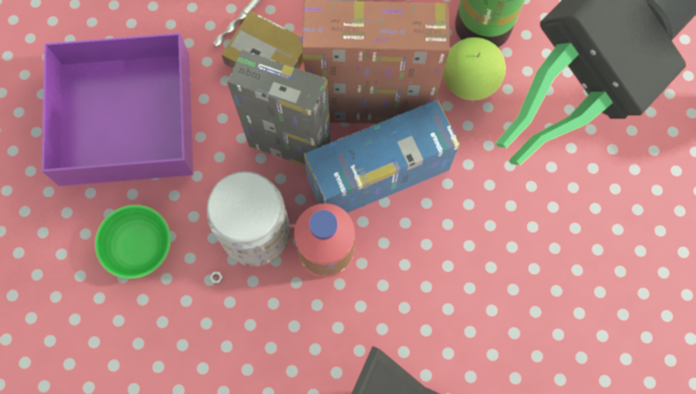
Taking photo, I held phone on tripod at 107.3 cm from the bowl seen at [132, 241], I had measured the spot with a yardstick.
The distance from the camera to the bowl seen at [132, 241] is 107.3 cm.
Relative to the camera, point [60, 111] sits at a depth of 112.2 cm.
